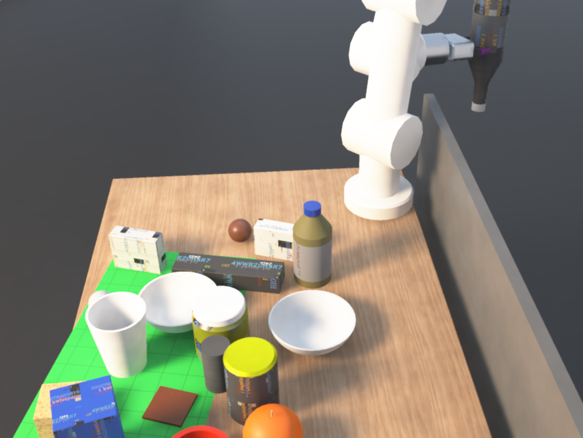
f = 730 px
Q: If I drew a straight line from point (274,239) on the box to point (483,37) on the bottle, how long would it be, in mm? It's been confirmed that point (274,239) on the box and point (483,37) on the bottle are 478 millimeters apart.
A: 478
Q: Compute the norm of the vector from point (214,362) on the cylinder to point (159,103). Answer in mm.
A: 1969
